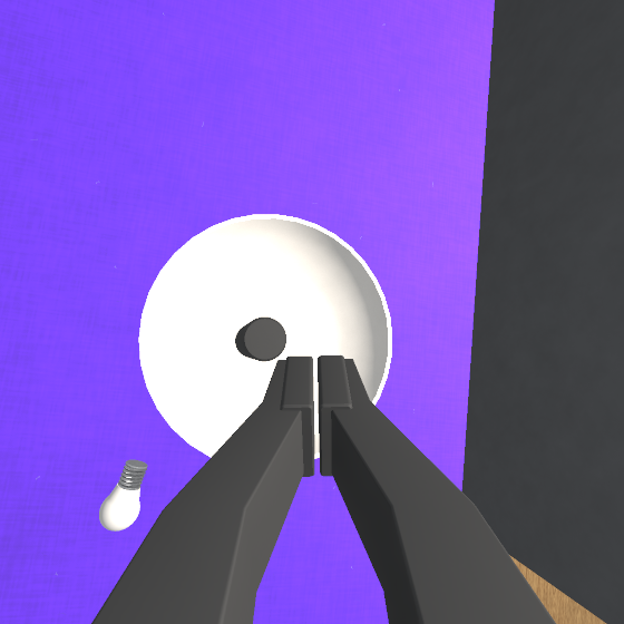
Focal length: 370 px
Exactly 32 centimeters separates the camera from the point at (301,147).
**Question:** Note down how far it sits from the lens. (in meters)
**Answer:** Depth: 0.32 metres.

